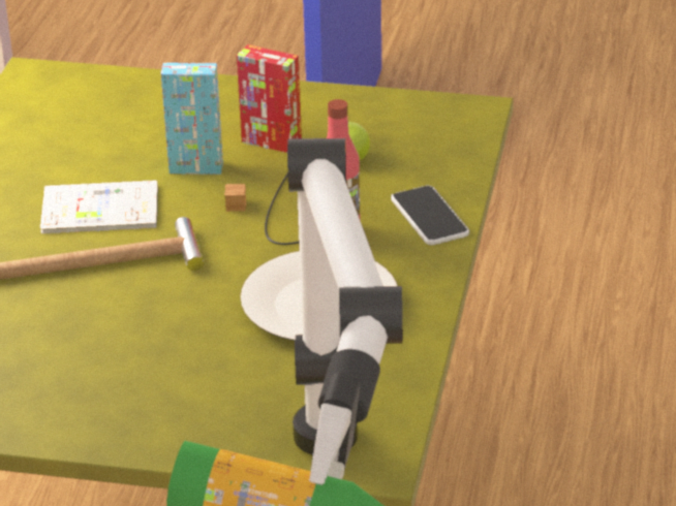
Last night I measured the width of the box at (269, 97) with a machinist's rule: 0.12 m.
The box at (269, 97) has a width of 0.12 m.
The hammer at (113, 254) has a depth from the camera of 3.65 m.
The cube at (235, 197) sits 3.79 m from the camera.
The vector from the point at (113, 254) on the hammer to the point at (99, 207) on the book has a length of 0.18 m.
